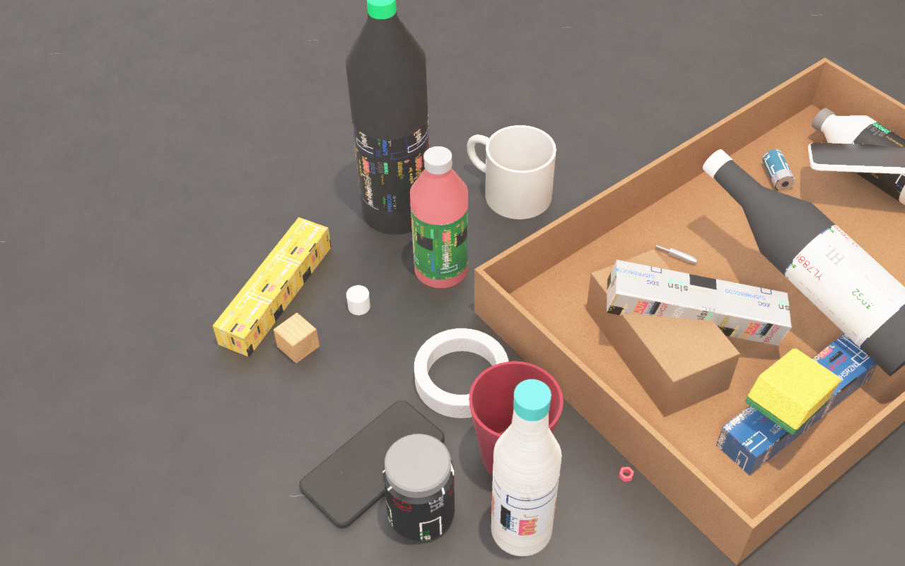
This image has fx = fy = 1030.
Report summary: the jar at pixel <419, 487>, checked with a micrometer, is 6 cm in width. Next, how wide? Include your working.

Physical span: about 6.0 cm (as stated)
No estimate is needed, so the answer is 6.0 cm.
